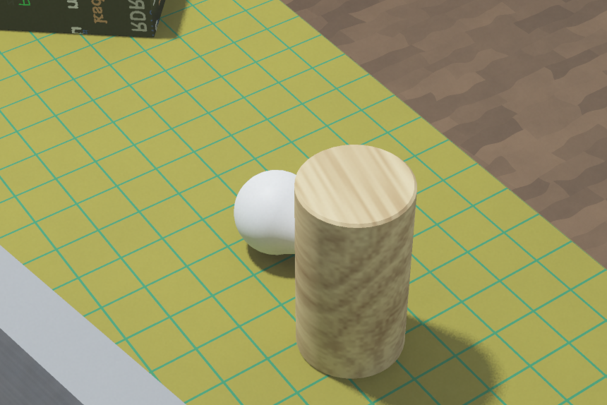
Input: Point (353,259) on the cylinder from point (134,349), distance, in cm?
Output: 8.5
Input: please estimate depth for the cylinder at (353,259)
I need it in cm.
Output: 34
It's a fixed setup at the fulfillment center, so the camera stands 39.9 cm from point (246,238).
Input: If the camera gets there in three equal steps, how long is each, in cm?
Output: 13.3
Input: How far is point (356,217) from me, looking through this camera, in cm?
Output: 33
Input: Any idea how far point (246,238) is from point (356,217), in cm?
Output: 7.7
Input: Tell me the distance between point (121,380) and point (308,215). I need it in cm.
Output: 12
